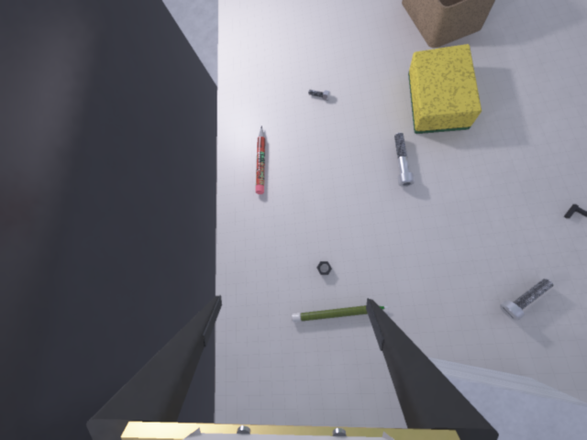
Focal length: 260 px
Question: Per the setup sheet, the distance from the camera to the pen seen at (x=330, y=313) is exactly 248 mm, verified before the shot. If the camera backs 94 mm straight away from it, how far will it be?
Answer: 342 mm

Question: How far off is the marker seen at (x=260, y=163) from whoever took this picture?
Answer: 307 mm

